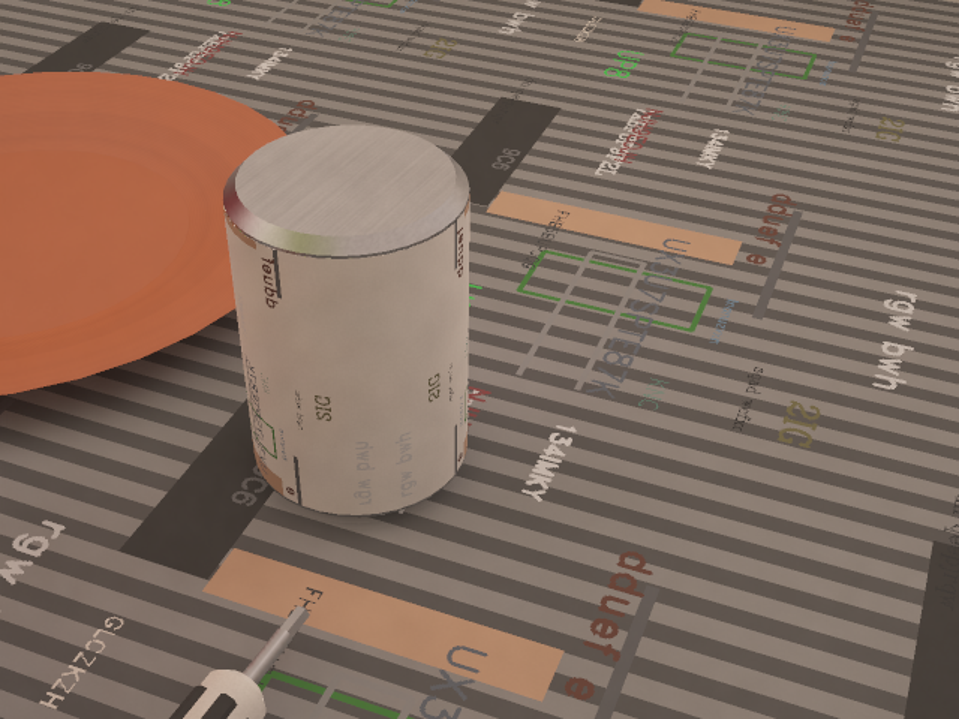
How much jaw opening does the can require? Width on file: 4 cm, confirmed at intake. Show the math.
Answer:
True span ≈ 4.0 cm (given)
There's nothing to calculate: the width is 4.0 cm.
